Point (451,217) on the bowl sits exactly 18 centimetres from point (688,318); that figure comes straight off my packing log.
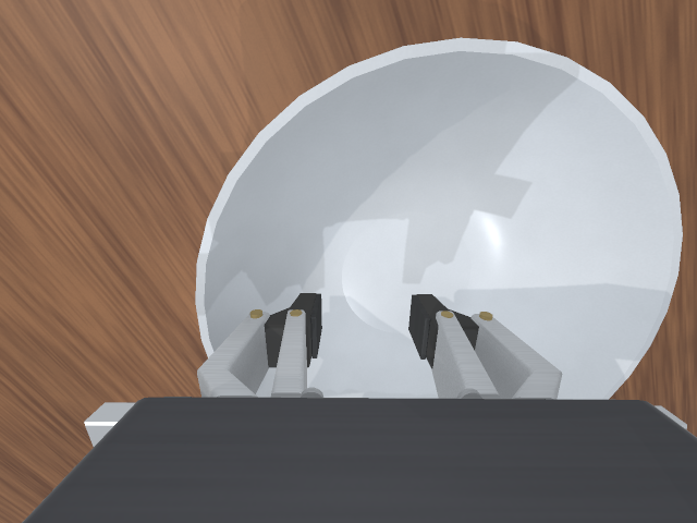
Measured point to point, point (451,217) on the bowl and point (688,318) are 18 centimetres apart.
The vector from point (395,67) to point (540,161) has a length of 7.4 centimetres.
